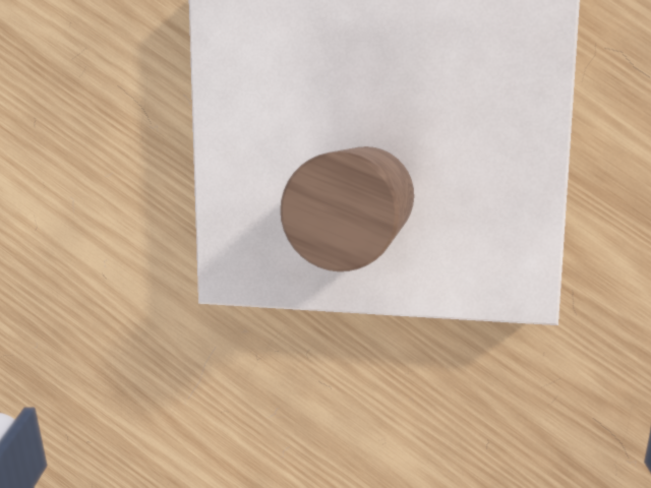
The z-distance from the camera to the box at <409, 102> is 201 millimetres.
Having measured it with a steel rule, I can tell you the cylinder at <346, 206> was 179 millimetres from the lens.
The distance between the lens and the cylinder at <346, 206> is 179 millimetres.
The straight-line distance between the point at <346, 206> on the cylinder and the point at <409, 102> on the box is 58 millimetres.
